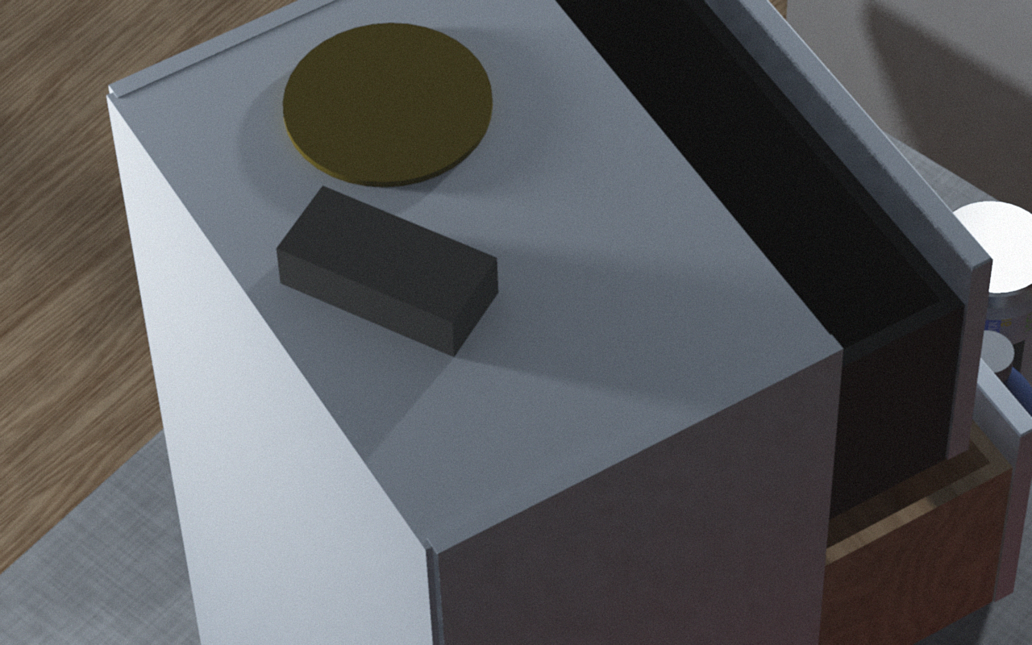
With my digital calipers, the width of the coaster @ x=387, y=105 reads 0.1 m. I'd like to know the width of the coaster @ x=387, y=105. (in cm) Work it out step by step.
Real size ≈ 10.0 cm, as given
So the width is 10.0 cm.
